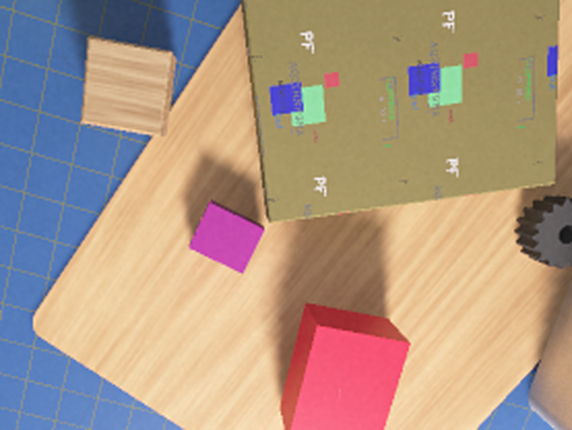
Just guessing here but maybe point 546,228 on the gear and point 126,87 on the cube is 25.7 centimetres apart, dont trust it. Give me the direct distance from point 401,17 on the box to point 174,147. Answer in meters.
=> 0.118 m
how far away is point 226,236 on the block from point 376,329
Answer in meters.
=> 0.088 m
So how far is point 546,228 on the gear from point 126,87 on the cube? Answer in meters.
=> 0.209 m
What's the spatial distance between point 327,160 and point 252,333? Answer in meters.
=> 0.101 m
